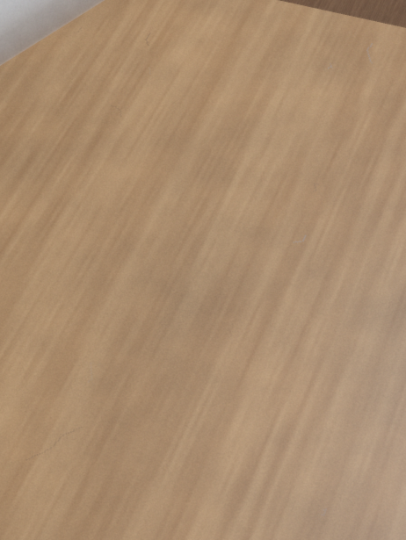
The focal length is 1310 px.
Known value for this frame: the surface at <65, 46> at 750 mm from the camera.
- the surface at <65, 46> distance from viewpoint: 750 mm
